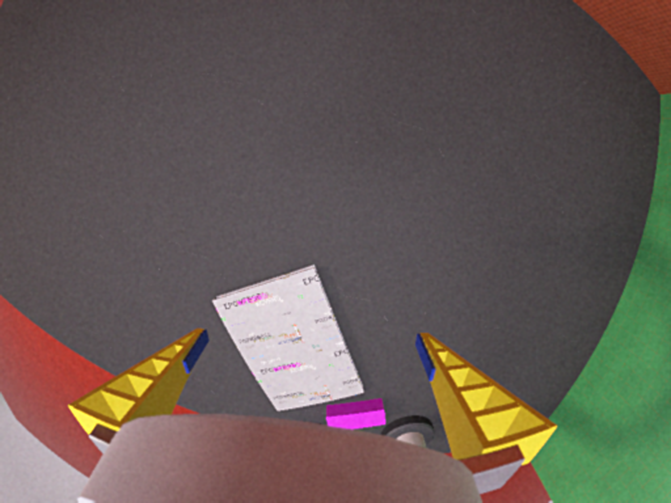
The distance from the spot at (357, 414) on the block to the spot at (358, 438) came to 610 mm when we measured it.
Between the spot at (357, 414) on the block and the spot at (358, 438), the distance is 610 mm.
